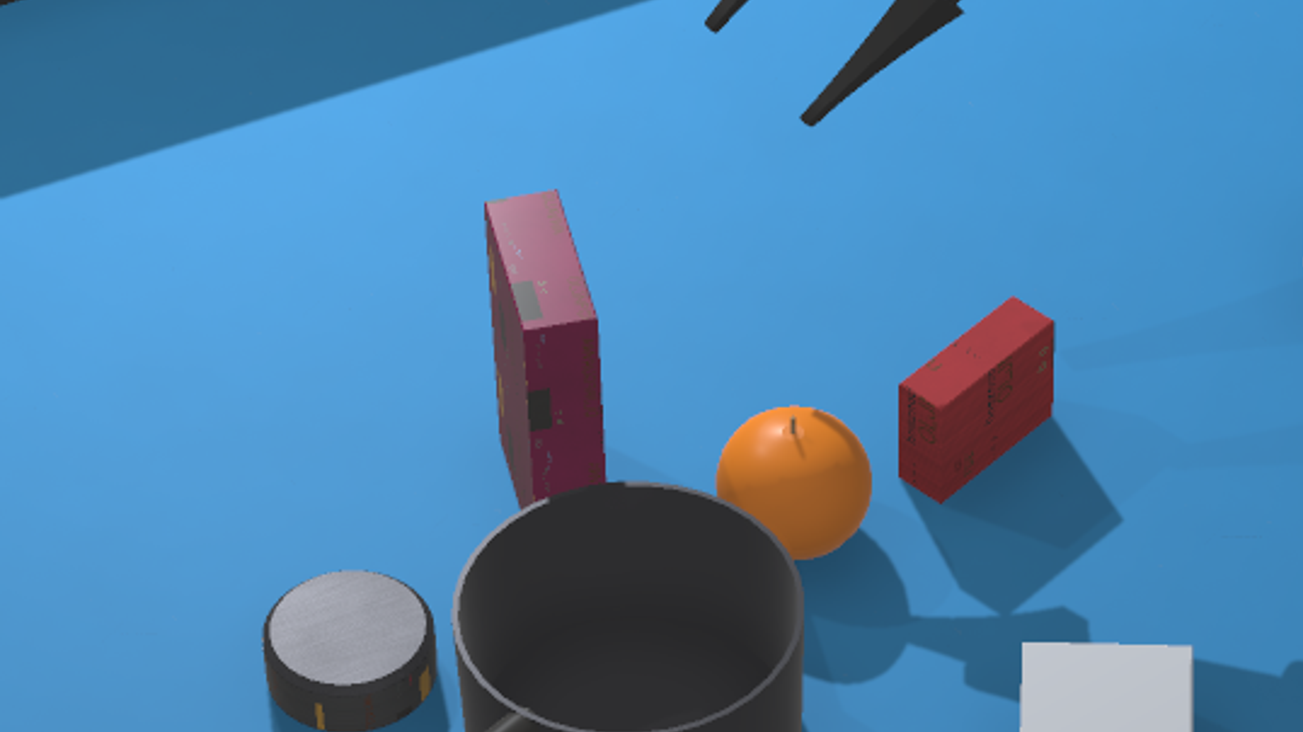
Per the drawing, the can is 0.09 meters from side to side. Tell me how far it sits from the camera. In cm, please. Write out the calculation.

True span ≈ 9.0 cm, as given
Edge pixels: (266, 658), (435, 644)
Span in the image = √((435 − 266)² + (658 − 644)²) = 170 px
Focal length ≈ 6100 px
Depth = focal length × true span / span in the image = 6100 × 9.0 / 170 = 322.9 cm
